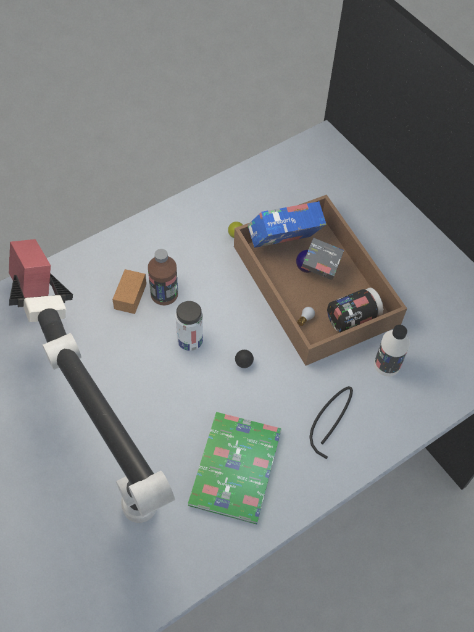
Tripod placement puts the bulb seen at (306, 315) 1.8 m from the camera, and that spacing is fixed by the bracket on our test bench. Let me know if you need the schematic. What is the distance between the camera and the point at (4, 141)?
About 3.28 m.

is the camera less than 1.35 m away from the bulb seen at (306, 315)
Nope.

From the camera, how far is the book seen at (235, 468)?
About 1.61 m.

